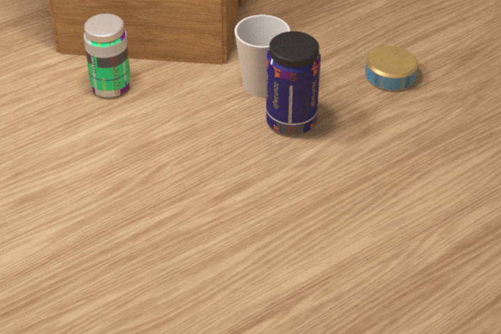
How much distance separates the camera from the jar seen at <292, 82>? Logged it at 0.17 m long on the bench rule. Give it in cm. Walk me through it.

Physical span: about 17.0 cm (your figure)
Endpoints: (292, 134), (294, 31)
Span in pixels = sqrt((294 - 292)^2 + (134 - 31)^2) = 103 px
Focal length: about 910 px
Depth = focal length * physical span / span in pixels = 910 * 17.0 / 103 = 150.2 cm
